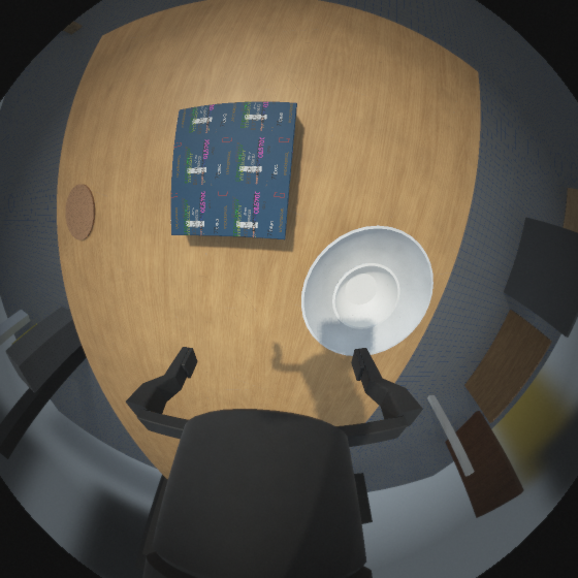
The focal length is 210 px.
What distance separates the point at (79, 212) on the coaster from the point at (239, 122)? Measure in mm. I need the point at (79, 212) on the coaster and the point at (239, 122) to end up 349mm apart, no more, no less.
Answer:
307
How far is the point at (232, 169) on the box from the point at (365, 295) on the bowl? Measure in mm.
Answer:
217
